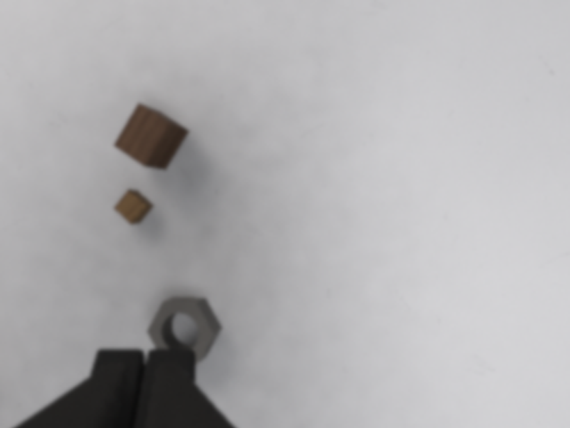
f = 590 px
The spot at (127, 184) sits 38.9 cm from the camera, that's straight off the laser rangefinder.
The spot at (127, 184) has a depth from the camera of 38.9 cm.
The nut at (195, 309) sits 36.2 cm from the camera.
